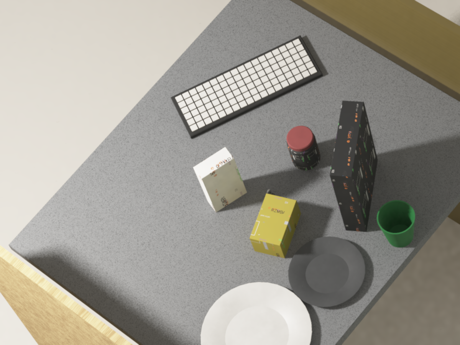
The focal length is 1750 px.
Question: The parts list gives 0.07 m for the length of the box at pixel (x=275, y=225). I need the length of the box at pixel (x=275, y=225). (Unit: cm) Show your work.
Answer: Actual size ≈ 7.0 cm (given)
There's nothing to calculate: the length is 7.0 cm.
